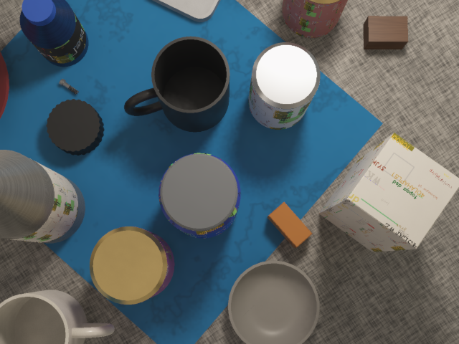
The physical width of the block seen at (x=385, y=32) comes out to 5 cm.
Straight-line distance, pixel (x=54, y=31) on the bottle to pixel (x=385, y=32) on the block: 35 cm.
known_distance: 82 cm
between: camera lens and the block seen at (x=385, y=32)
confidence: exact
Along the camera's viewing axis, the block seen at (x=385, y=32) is 82 cm out.
